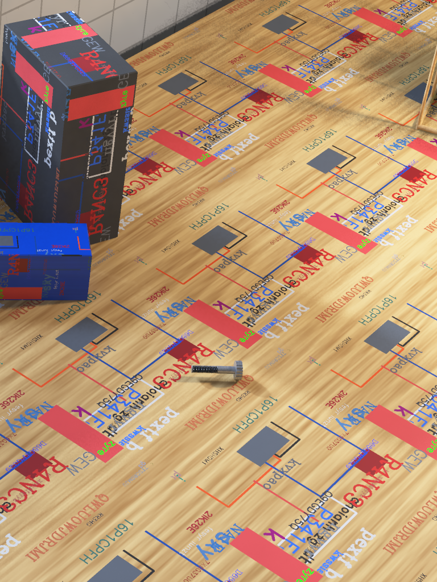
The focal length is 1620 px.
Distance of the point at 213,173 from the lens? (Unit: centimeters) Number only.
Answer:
141.3
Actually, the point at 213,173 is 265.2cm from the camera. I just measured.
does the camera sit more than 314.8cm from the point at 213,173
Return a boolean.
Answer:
false
